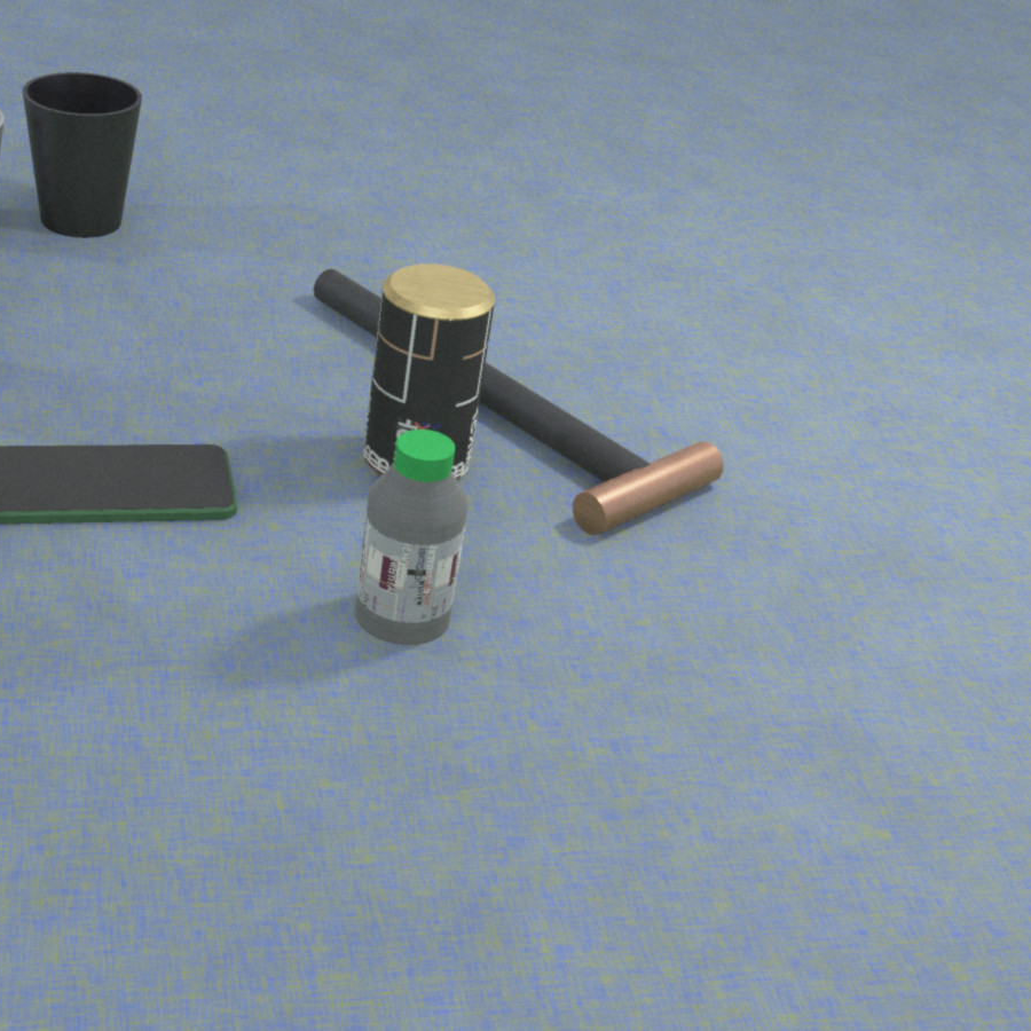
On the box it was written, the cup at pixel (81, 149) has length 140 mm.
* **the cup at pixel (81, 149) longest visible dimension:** 140 mm.
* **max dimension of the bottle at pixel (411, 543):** 133 mm.
